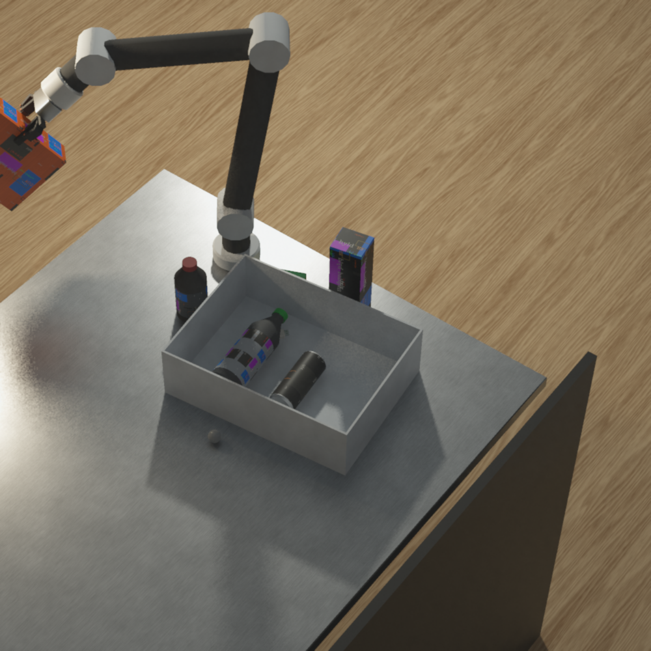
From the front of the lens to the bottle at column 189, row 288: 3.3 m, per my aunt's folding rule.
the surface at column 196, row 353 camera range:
3.31 m.
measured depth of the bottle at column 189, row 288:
3.3 m.
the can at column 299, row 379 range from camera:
3.21 m.
